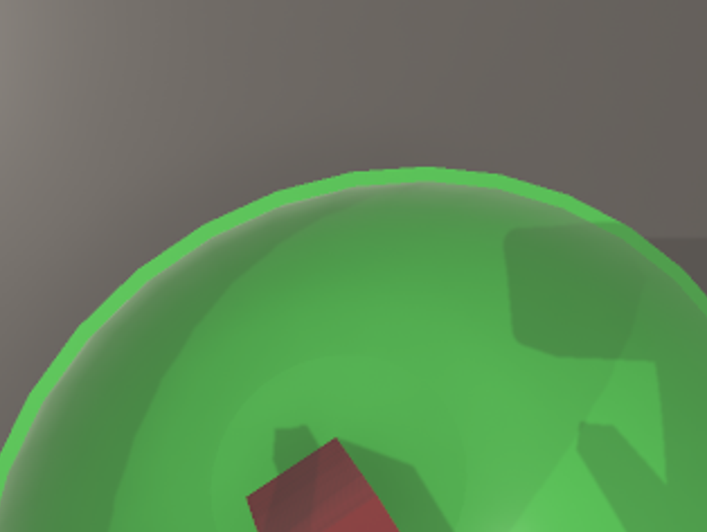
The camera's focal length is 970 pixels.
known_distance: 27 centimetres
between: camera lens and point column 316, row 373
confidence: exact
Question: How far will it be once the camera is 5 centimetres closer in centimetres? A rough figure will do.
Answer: 22

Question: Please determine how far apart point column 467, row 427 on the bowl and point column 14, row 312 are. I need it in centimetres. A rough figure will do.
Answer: 13

